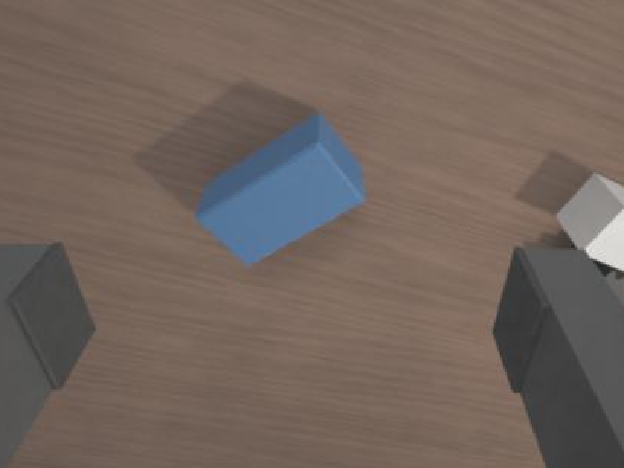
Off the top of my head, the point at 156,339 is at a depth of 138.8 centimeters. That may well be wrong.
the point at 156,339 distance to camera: 29.1 centimeters
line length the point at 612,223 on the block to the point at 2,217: 28.1 centimeters
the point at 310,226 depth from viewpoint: 19.7 centimeters
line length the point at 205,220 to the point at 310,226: 4.3 centimeters
